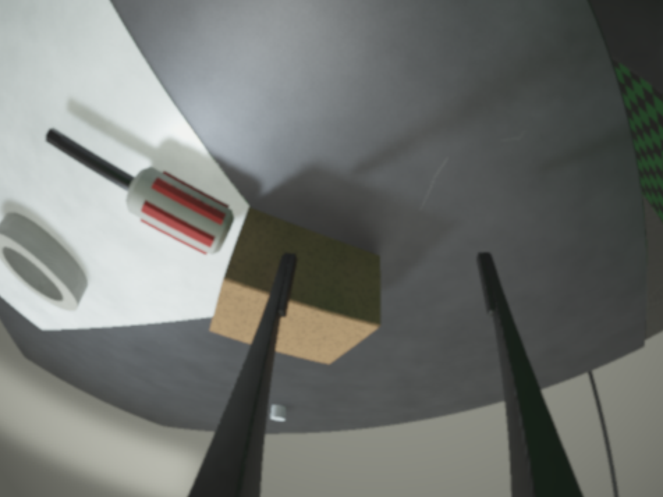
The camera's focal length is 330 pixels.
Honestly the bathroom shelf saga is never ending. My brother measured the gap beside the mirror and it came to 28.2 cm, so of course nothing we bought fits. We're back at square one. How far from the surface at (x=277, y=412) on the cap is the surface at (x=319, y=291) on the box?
41.6 cm
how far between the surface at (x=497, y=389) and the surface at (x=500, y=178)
36.2 cm
